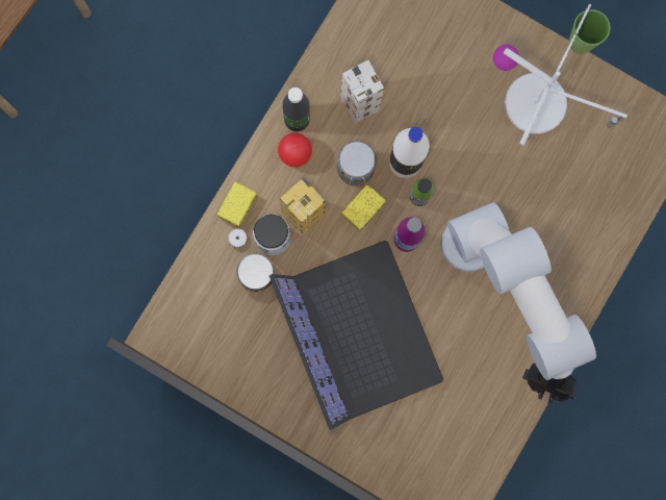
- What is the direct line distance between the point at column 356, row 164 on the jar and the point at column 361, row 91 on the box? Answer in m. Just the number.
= 0.18
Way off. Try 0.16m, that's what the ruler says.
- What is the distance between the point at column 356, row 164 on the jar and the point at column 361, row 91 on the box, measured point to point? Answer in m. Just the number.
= 0.16
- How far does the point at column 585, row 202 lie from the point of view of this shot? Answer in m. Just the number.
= 2.57
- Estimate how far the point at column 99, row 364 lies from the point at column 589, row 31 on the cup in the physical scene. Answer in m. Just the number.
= 1.6
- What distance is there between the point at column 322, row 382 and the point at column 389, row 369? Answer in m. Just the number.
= 0.19
